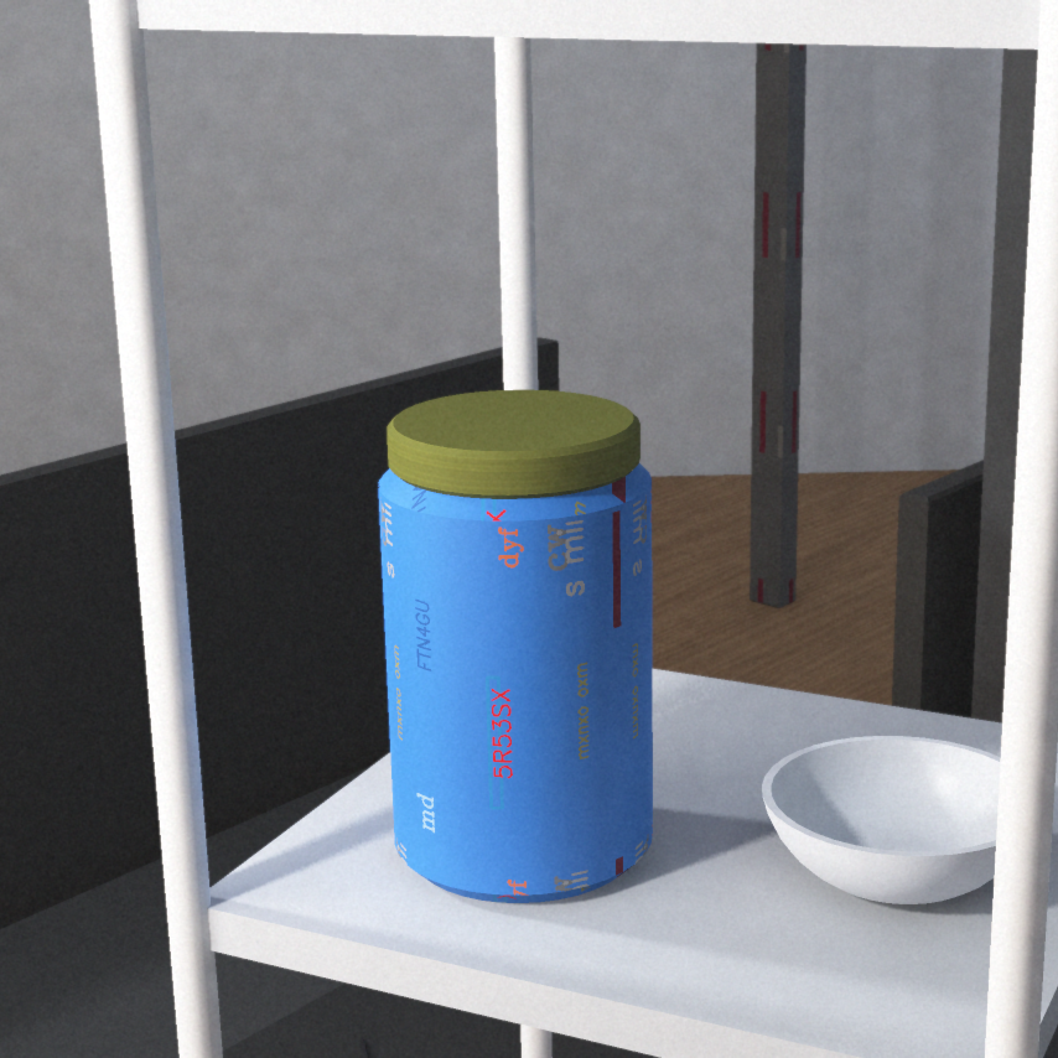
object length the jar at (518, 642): 0.164 m
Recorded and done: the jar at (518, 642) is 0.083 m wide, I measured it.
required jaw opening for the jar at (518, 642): 0.083 m
